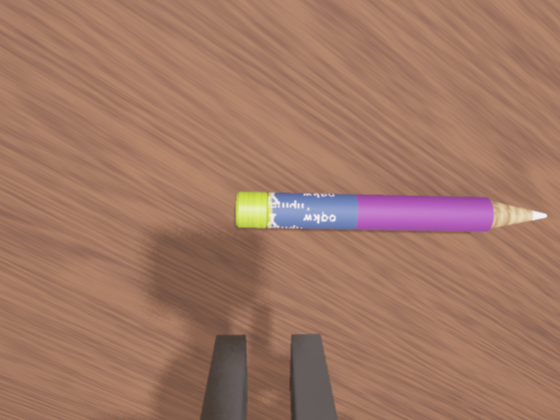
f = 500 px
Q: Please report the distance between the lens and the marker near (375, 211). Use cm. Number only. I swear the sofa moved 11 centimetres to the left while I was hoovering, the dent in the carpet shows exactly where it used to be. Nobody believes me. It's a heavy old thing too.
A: 20.6
